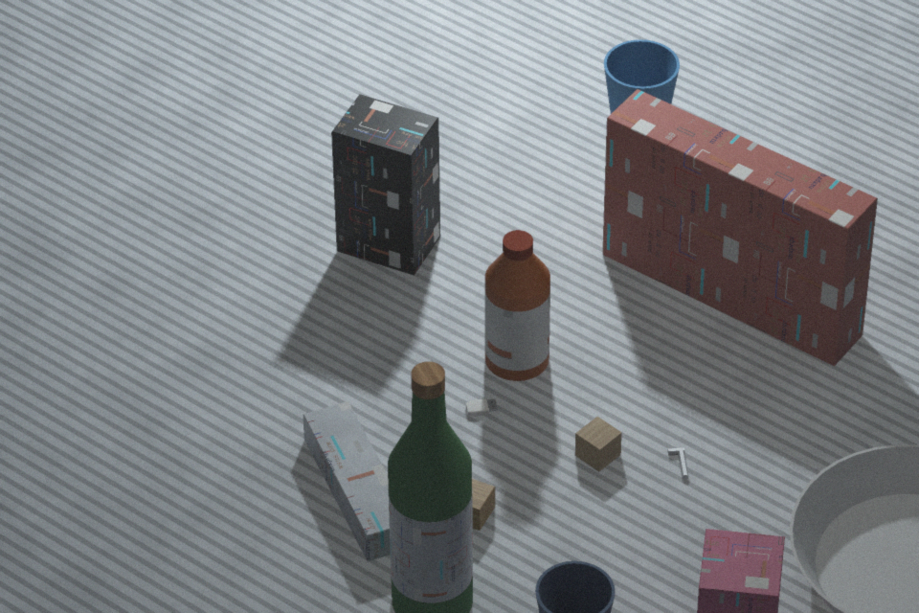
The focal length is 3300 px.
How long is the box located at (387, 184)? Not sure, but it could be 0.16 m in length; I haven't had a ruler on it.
0.18 m.
